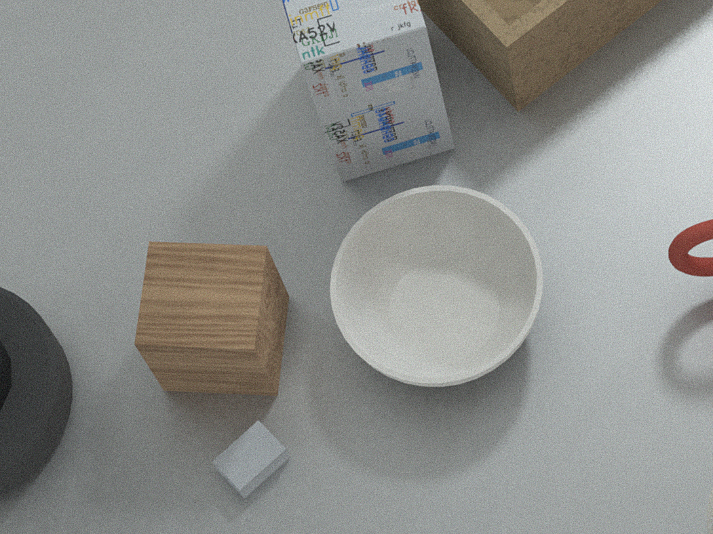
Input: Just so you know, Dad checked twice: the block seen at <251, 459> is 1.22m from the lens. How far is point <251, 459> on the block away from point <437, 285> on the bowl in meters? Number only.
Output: 0.13
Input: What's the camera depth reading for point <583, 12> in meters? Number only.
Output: 1.25
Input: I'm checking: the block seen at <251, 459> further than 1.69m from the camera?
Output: no
